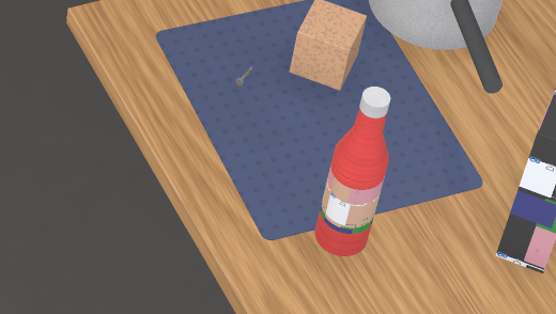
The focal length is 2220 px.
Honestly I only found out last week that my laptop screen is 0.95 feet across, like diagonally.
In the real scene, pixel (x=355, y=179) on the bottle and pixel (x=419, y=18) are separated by 1.2 feet, point to point.
